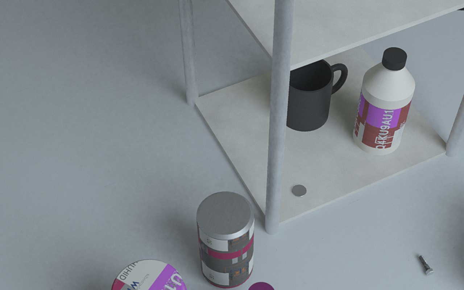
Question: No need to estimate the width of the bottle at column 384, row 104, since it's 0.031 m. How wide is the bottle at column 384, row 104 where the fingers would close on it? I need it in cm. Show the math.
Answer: Real size = 3.1 cm (given)
There's nothing to calculate: the width is 3.1 cm.
